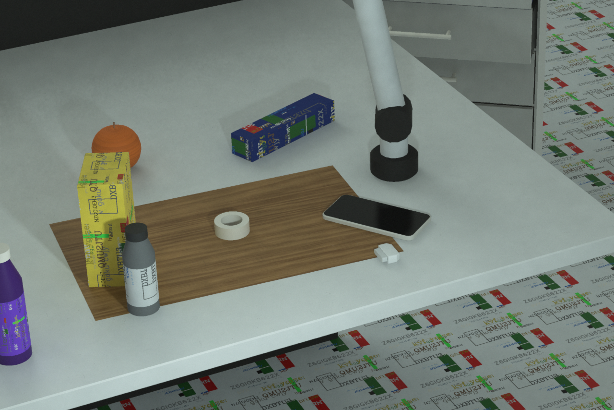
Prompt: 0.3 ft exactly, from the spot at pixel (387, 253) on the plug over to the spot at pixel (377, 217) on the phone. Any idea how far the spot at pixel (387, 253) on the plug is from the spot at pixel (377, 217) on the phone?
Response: 0.3 ft

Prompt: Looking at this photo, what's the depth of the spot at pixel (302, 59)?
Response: about 8.1 ft

